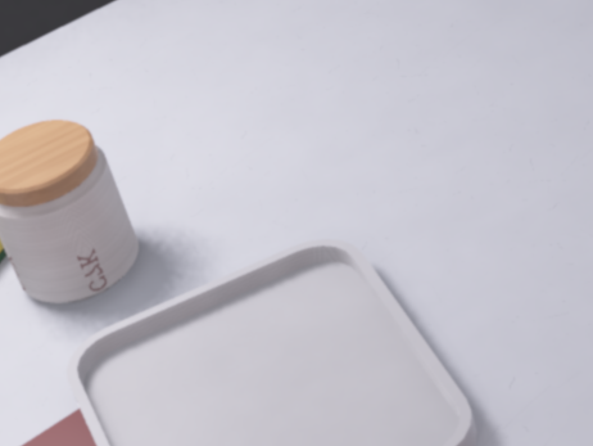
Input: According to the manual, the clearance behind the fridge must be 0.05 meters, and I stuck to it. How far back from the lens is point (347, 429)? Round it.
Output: Roughly 1.18 meters
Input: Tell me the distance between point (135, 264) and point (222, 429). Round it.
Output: Roughly 0.2 meters
